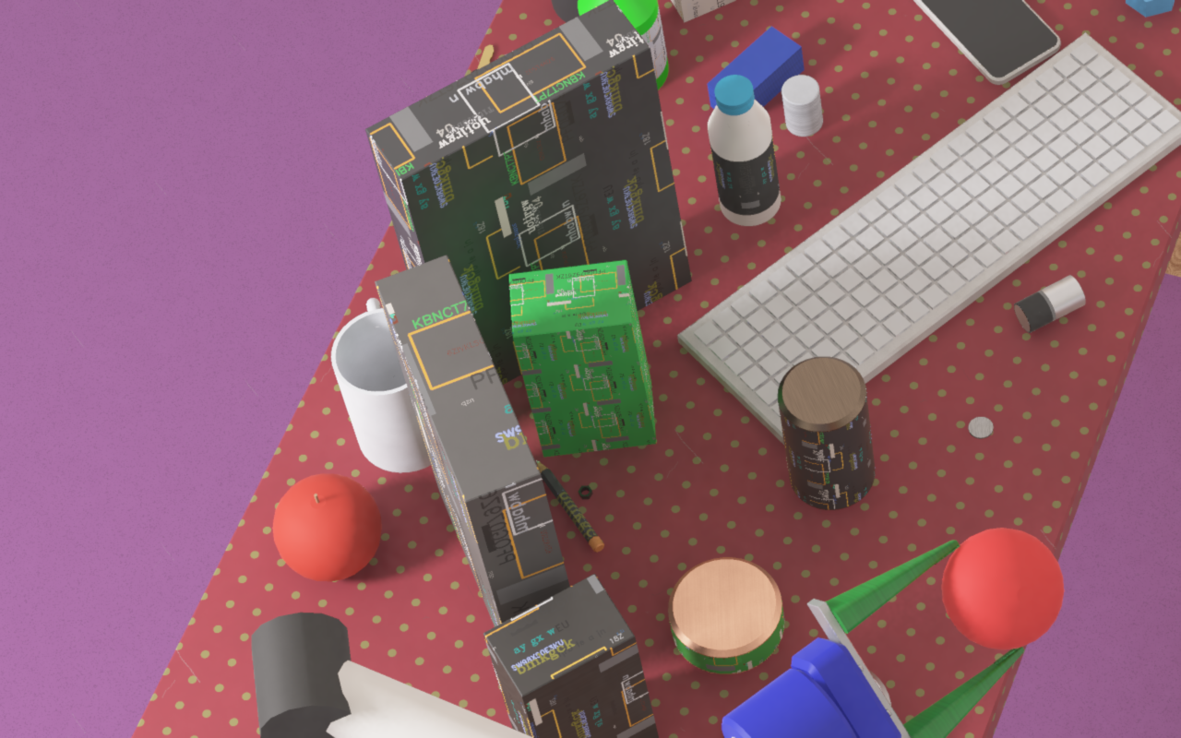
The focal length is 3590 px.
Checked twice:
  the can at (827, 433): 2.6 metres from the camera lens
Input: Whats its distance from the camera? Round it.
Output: 2.6 metres
